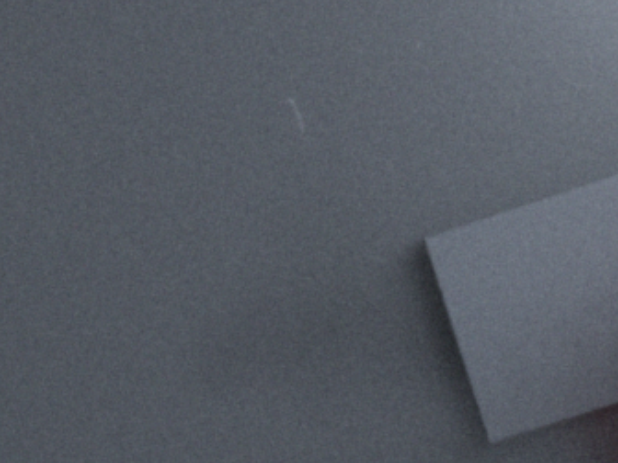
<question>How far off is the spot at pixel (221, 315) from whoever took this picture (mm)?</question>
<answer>166mm</answer>
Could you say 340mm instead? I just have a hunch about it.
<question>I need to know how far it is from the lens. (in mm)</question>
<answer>166mm</answer>
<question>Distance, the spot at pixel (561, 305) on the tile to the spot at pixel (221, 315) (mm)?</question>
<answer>86mm</answer>
